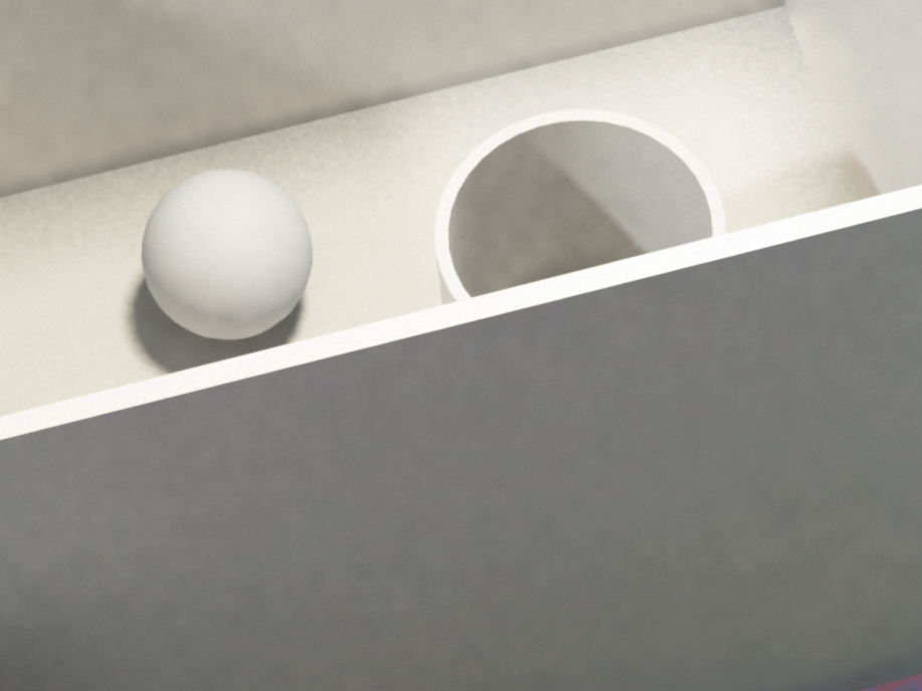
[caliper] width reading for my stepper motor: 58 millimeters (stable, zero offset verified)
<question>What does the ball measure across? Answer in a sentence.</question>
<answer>For the ball, the width is 42 millimeters.</answer>
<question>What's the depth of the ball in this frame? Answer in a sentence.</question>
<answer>The camera is separated from the ball by 913 millimeters.</answer>
